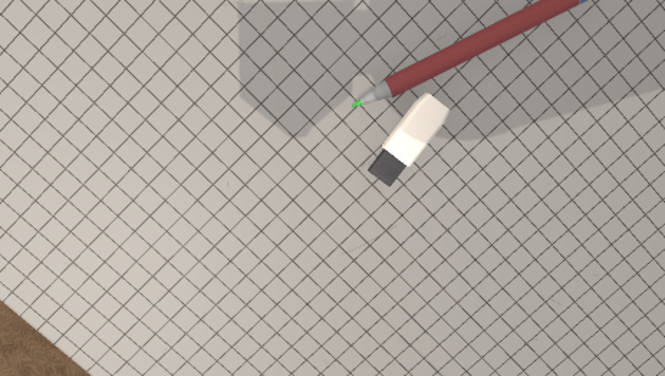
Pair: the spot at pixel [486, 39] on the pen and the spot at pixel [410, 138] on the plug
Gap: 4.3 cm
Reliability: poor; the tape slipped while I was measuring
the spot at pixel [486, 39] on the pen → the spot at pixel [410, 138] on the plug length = 5.1 cm.
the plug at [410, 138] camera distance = 31.3 cm.
